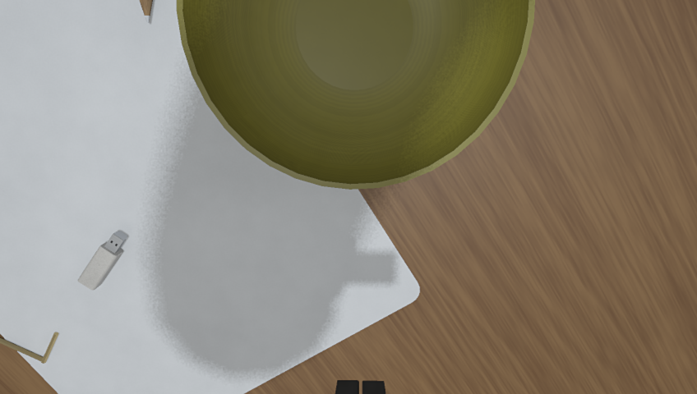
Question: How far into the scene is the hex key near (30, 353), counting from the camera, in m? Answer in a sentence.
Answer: Its depth is about 0.3 m.

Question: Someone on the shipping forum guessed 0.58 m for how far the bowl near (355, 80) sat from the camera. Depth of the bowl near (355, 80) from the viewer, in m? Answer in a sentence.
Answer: I'd estimate 0.24 m.

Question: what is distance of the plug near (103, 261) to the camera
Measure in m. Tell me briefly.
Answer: 0.27 m or so.

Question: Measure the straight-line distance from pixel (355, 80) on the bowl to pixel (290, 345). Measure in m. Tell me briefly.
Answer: Looks like 0.2 m.

